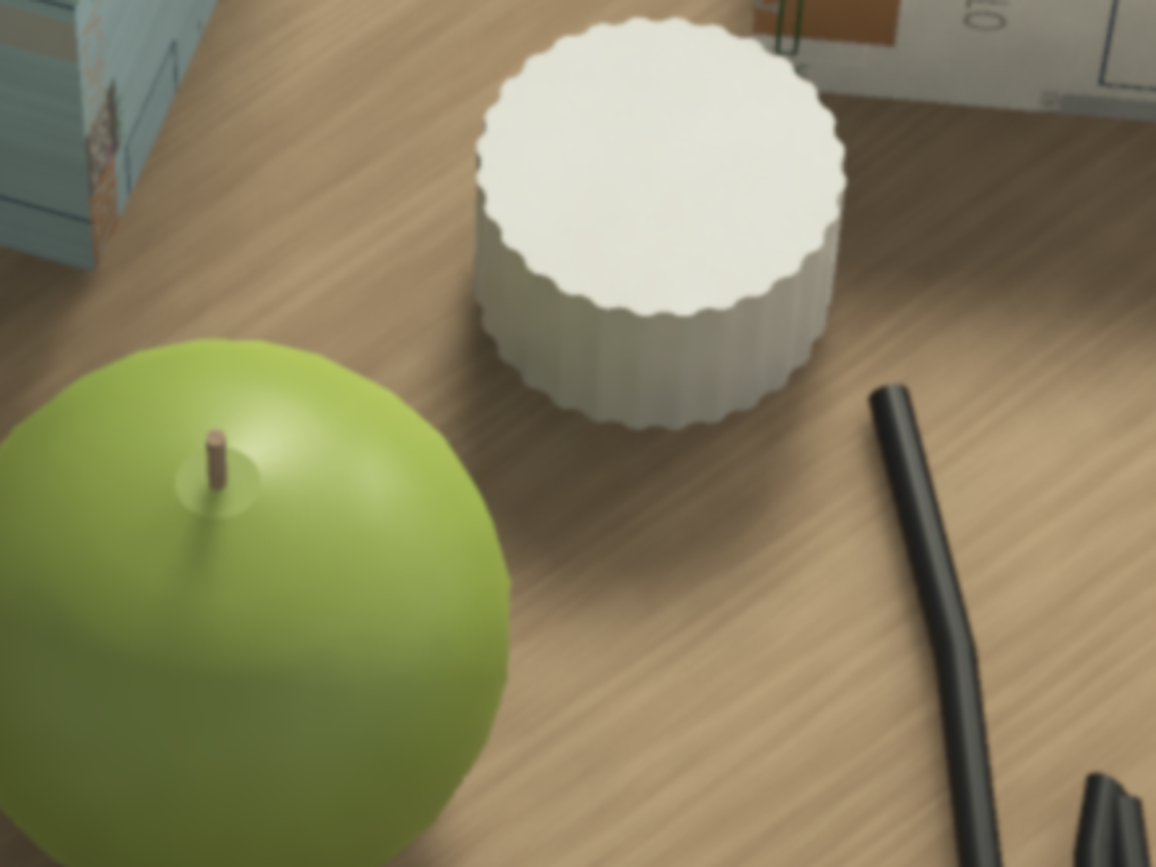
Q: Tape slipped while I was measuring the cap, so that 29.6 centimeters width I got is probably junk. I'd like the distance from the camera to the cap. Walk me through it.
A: True size ~ 5.0 cm
Endpoints: (478, 218), (837, 229)
Size in the image = sqrt((837 - 478)**2 + (229 - 218)**2) = 359 px
Focal length ~ 5410 px
Distance from the camera = focal length * true size / size in the image = 5410 * 5.0 / 359 = 75.3 cm
